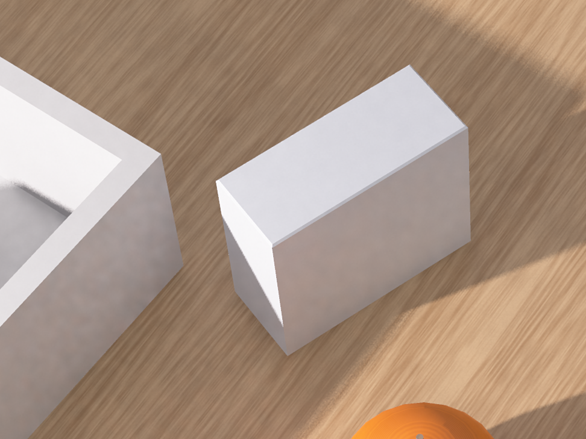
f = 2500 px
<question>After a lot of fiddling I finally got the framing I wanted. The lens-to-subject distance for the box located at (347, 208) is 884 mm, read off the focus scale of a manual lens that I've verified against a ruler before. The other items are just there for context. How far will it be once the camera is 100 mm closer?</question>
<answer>784 mm</answer>
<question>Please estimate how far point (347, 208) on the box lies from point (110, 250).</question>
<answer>88 mm</answer>
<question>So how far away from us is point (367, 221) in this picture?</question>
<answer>899 mm</answer>
